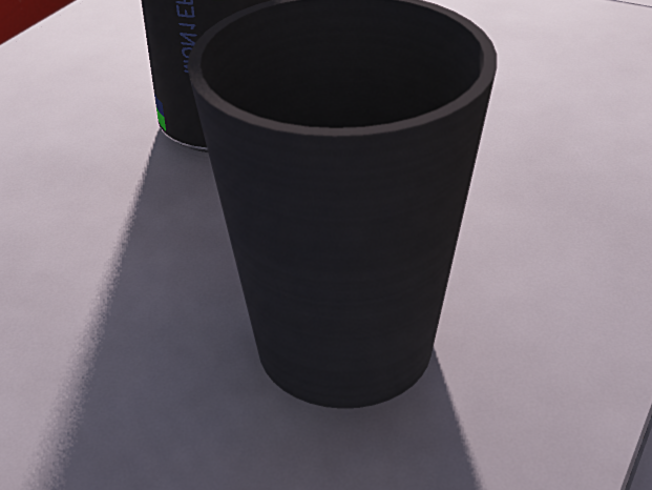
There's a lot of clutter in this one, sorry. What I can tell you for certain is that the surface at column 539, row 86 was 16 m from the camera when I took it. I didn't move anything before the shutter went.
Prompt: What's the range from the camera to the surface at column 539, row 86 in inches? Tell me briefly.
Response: It looks closer to 15.9 inches, so I'd double-check that 16 m.

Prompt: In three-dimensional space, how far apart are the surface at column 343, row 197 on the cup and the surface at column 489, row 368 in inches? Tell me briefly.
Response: Straight line: 3.5 inches.

